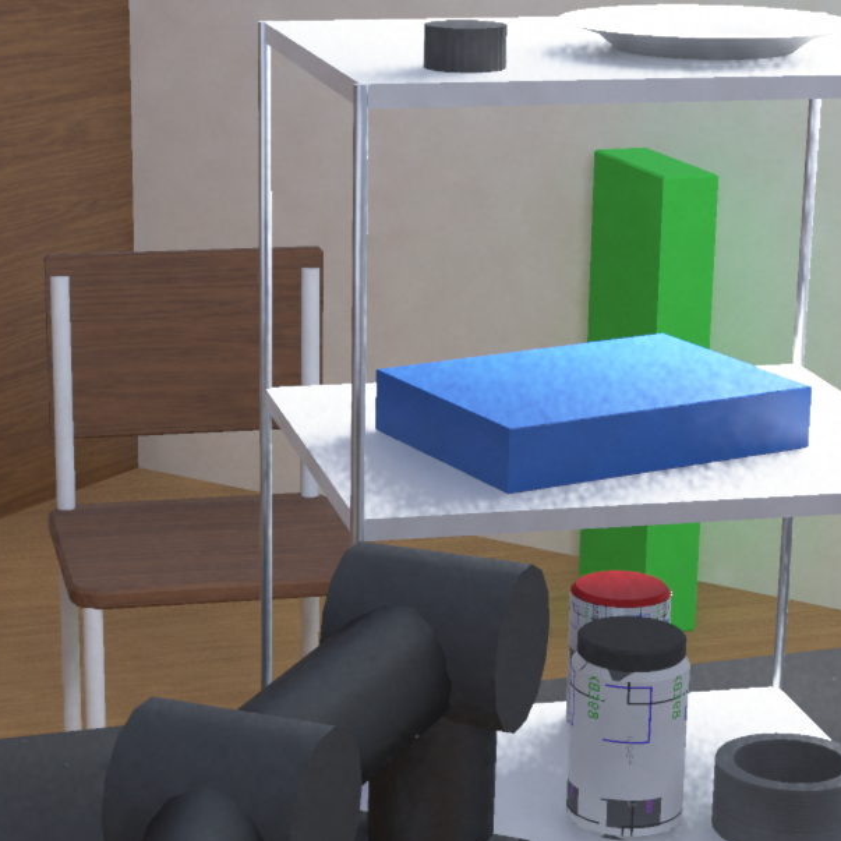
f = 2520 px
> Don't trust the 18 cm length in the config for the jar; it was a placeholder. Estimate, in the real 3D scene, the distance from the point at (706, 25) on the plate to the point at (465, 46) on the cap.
The 3D distance between the point at (706, 25) on the plate and the point at (465, 46) on the cap comes to 25 cm.
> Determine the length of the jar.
The true length of the jar, not its pixel size, is 15 cm.
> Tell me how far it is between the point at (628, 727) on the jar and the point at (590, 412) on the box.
Taking depth into account, the point at (628, 727) on the jar and the point at (590, 412) on the box are 22 cm apart.
